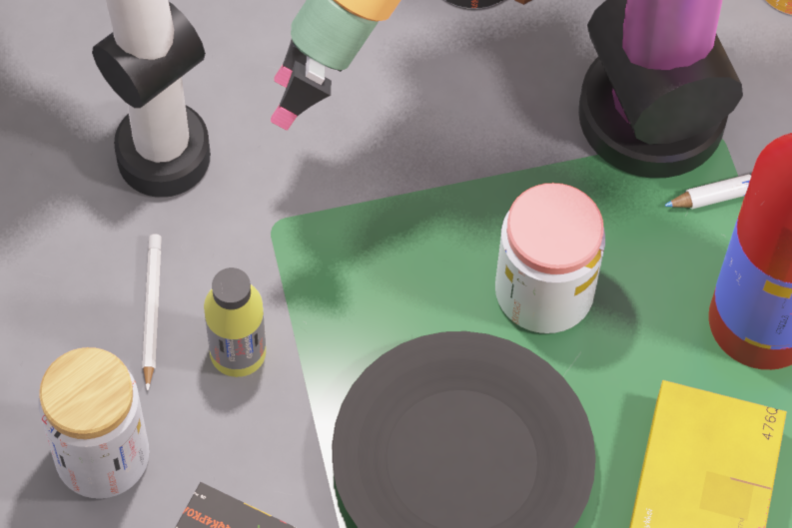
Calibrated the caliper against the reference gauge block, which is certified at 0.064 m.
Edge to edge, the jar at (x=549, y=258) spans 0.08 m.
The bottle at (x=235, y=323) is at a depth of 1.67 m.
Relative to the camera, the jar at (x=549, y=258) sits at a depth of 1.67 m.
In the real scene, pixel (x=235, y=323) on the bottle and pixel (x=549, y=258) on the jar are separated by 0.25 m, point to point.
